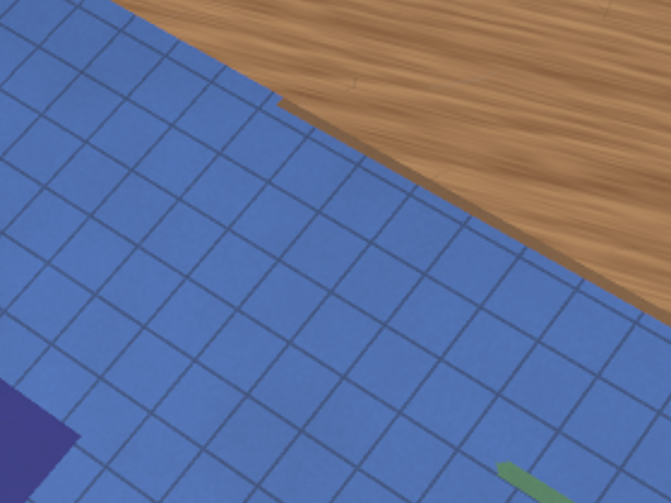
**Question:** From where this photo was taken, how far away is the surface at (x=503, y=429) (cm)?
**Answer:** 17.6 cm

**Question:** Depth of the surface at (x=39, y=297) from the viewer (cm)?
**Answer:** 19.5 cm

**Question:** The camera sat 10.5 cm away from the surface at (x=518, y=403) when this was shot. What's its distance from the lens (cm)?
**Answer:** 10.5 cm

